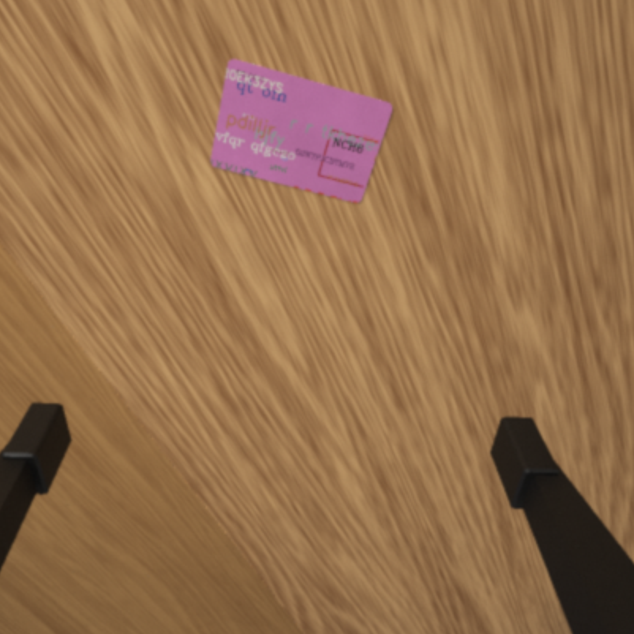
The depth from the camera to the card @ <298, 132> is 0.315 m.
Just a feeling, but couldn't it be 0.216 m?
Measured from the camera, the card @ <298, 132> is 0.315 m away.
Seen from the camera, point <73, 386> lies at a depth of 1.31 m.
